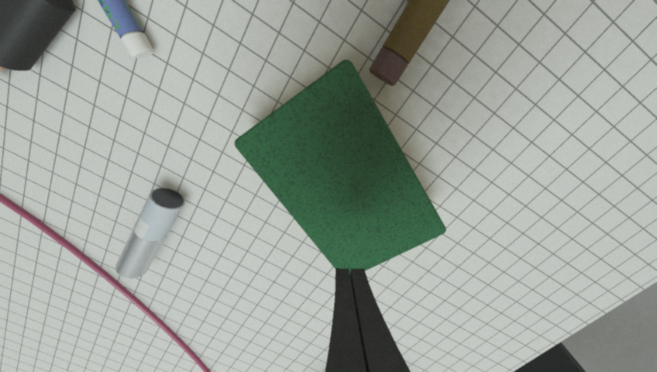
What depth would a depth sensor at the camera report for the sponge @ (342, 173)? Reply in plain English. The distance from the camera to the sponge @ (342, 173) is 0.115 m.
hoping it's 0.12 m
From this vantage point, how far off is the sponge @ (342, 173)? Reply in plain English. The sponge @ (342, 173) has a depth from the camera of 0.115 m.
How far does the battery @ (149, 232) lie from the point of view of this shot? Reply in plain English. Seen from the camera, the battery @ (149, 232) lies at a depth of 0.145 m.
